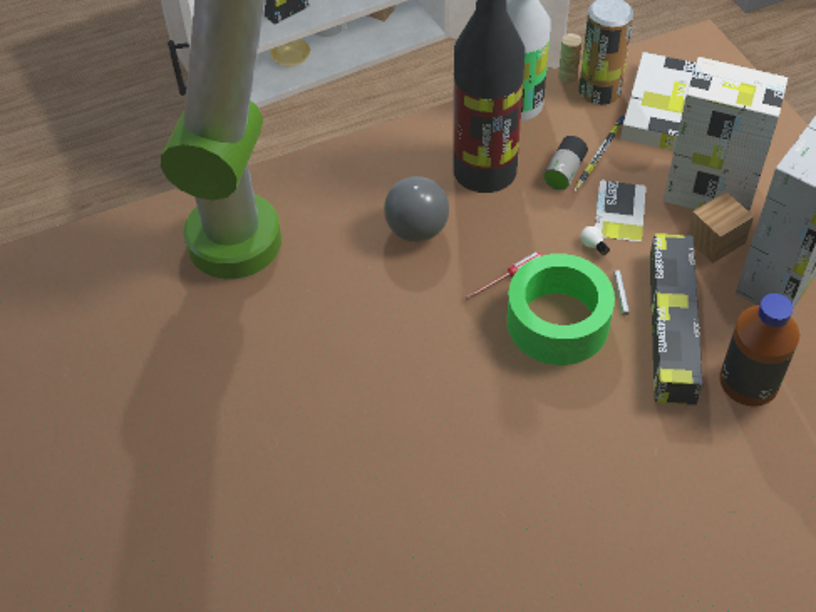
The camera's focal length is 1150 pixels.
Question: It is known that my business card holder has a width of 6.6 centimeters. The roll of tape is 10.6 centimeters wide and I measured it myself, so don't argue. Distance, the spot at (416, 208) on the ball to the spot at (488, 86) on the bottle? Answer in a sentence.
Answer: The vector from the spot at (416, 208) on the ball to the spot at (488, 86) on the bottle has a length of 15.2 centimeters.

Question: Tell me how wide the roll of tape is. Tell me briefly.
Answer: In reality, the roll of tape is 10.6 centimeters wide.

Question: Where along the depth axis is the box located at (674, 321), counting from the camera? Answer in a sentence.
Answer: The box located at (674, 321) has a depth from the camera of 117.5 centimeters.

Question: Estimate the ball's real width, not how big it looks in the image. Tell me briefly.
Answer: The ball measures 6.9 centimeters across.

